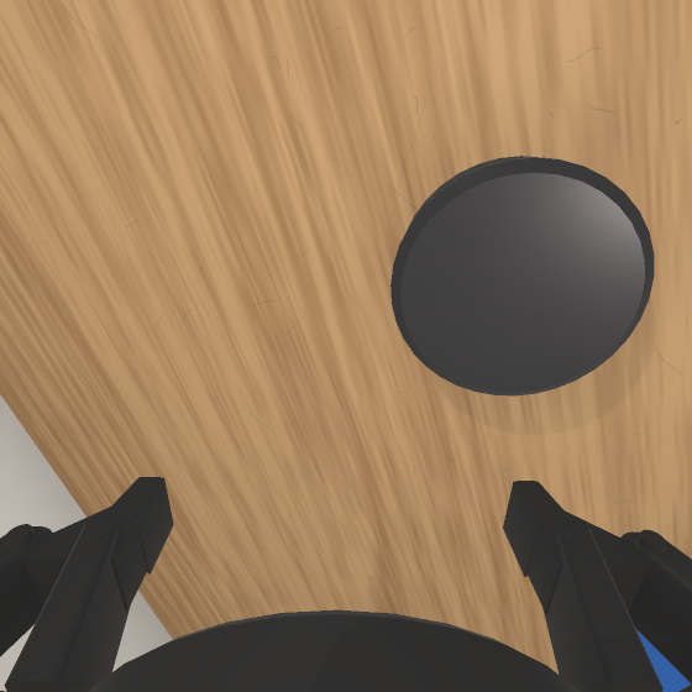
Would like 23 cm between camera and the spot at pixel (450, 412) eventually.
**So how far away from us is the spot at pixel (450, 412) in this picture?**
Around 21 cm

